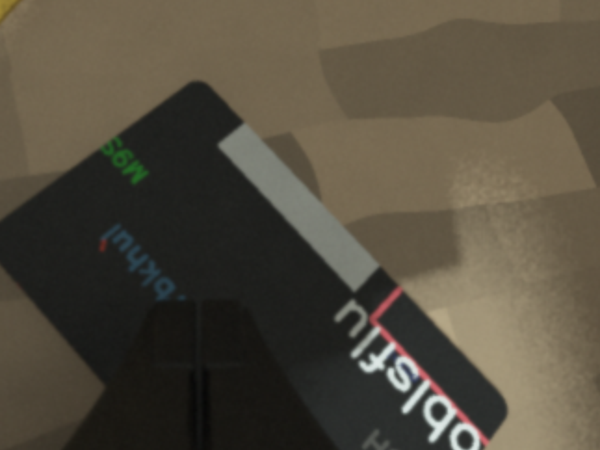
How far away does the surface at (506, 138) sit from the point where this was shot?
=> roughly 178 mm
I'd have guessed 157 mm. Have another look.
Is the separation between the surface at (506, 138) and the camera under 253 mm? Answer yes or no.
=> yes
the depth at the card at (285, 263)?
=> roughly 145 mm
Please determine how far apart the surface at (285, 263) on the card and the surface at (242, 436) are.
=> roughly 58 mm
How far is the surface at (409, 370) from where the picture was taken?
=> roughly 148 mm
